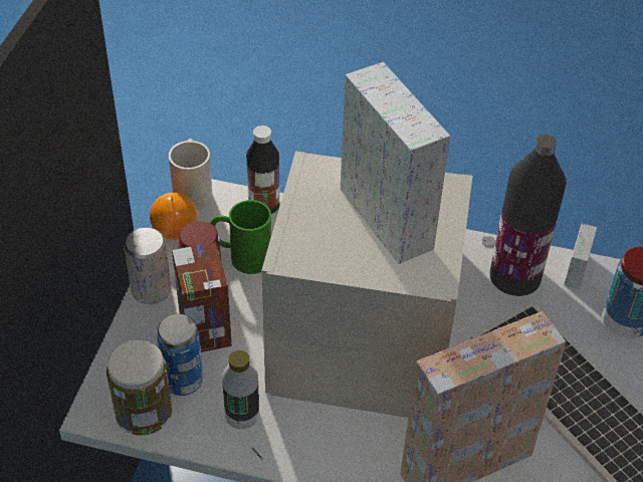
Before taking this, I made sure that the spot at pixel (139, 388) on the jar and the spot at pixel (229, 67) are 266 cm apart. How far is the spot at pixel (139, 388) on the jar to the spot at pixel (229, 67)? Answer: It comes to 266 cm.
